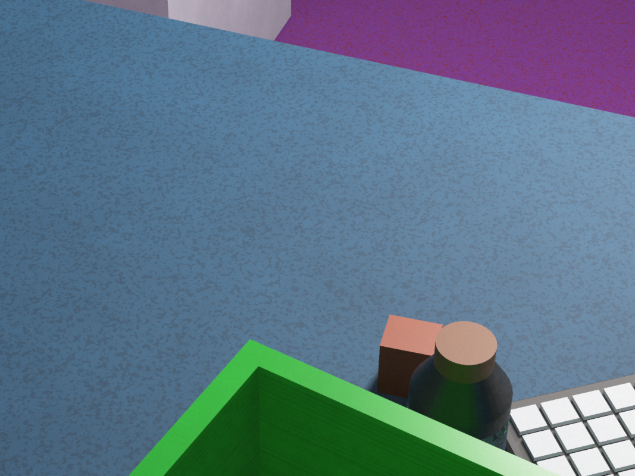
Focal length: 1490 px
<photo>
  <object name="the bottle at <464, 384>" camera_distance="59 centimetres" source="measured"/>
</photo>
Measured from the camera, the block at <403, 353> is 66.8 centimetres away.
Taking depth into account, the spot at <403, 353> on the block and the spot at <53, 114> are 28.7 centimetres apart.
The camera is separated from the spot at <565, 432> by 65.3 centimetres.
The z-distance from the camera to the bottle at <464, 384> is 59 centimetres.
